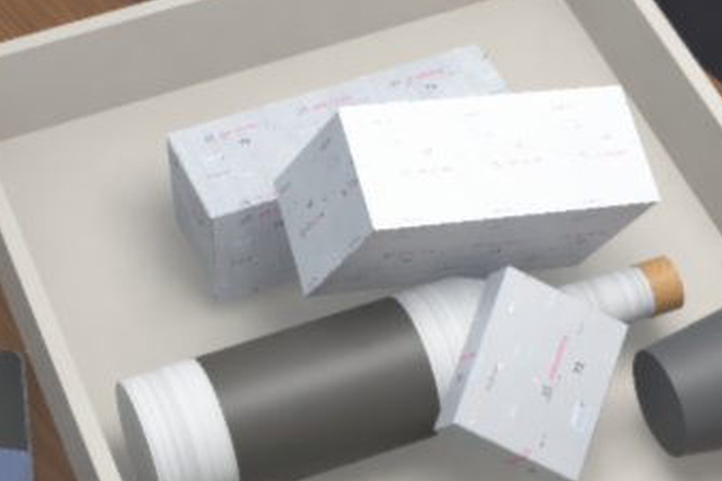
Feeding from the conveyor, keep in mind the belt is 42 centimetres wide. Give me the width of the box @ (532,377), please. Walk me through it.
Depth ≈ 116.8 cm
Edge pixels: (461, 352), (602, 402)
Size in the image = √((602 − 461)² + (402 − 352)²) = 150 px
Focal length ≈ 2330 px
Real size = depth × size in the image ÷ focal length = 116.8 × 150 ÷ 2330 = 7.5 cm
